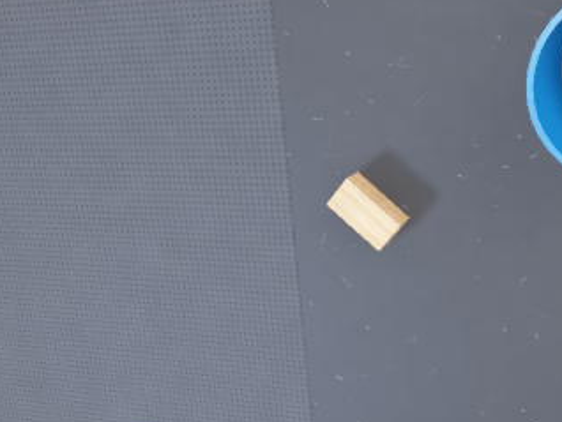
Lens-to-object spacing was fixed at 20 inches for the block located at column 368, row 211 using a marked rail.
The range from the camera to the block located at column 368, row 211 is 20 inches.
